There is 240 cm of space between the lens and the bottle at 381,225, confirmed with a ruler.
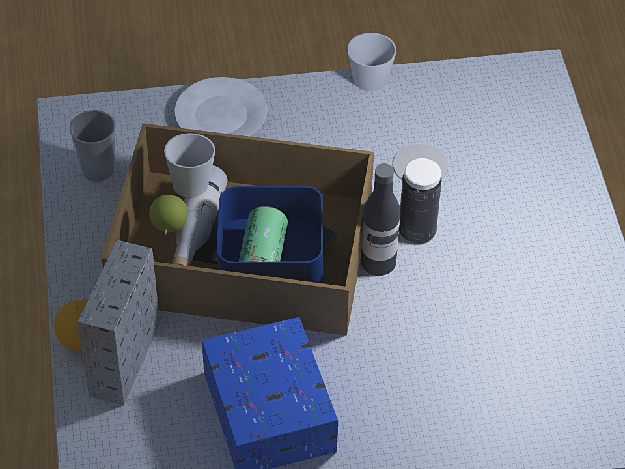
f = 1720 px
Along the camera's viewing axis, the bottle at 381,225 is 240 cm out.
